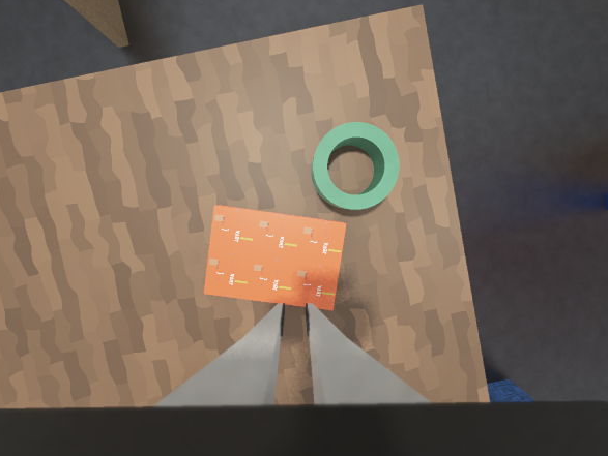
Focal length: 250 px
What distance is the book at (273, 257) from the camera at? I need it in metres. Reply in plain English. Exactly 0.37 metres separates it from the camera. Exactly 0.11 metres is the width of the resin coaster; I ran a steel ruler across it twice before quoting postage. No need to estimate: it's 0.37 metres.
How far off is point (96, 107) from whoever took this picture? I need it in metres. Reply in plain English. It's 0.36 metres away.
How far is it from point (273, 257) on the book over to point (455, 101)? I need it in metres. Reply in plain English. I get 1.32 metres.
